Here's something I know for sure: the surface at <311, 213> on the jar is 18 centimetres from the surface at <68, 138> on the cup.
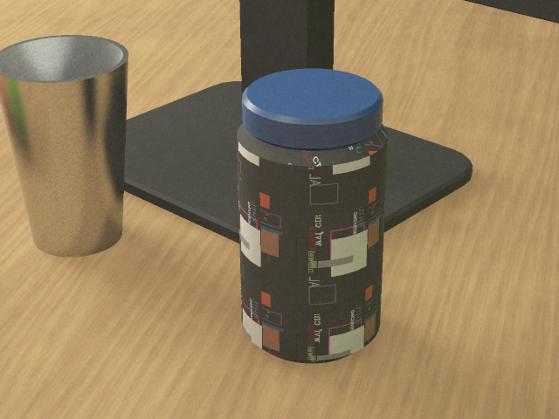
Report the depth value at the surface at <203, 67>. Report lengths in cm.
101
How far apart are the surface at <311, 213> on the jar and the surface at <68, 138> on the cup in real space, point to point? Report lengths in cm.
18
